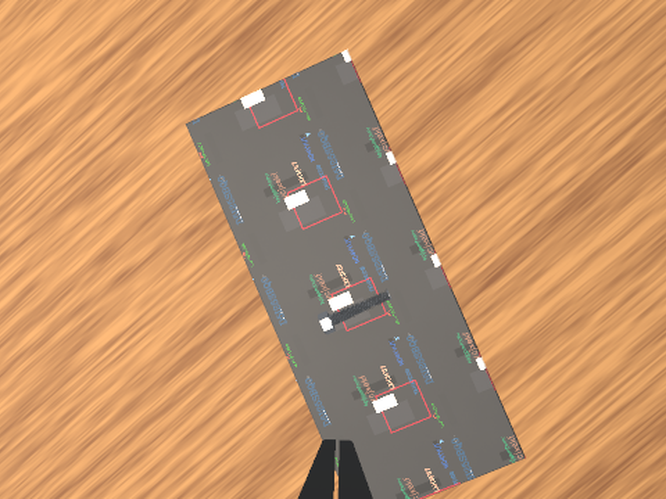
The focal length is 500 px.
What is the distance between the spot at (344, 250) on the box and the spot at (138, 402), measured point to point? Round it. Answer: 7 inches
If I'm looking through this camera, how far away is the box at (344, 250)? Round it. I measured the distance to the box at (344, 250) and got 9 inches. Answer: 9 inches
